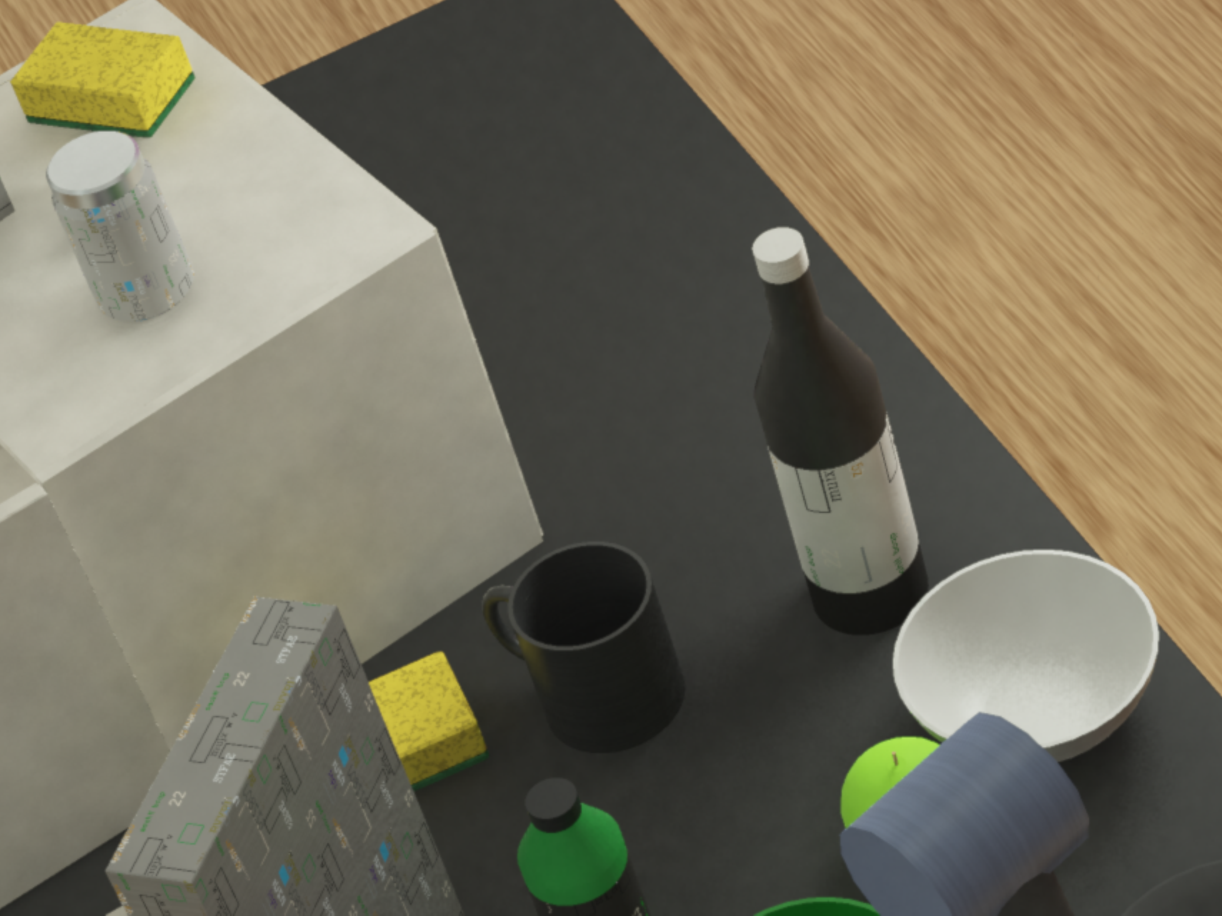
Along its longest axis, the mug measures 13 cm.
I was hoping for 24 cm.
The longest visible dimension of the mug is 13 cm.
